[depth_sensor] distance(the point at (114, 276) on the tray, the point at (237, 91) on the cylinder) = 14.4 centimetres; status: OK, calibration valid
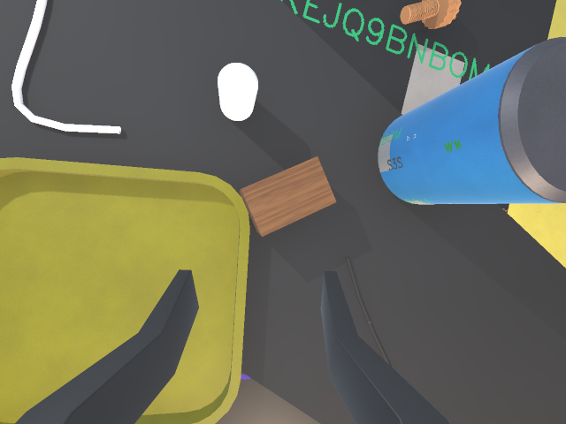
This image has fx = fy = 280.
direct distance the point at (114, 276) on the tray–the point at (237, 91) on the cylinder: 14.4 centimetres.
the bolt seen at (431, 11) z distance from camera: 21.1 centimetres.
